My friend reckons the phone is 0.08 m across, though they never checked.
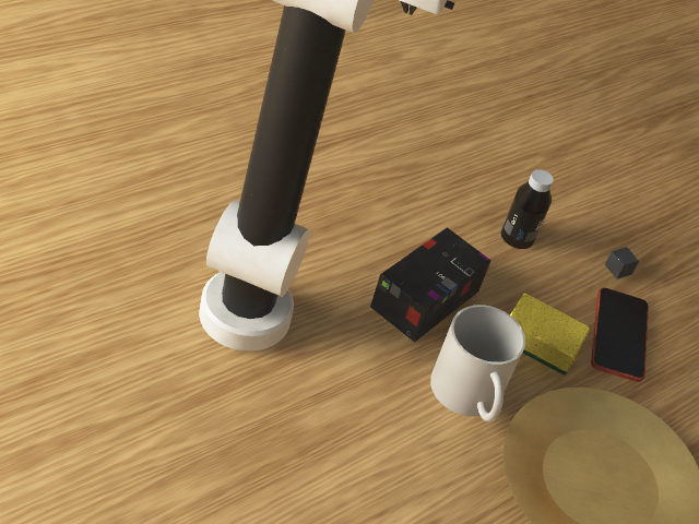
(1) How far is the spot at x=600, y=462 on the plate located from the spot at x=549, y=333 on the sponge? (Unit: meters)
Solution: 0.17
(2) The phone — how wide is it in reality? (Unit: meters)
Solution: 0.07
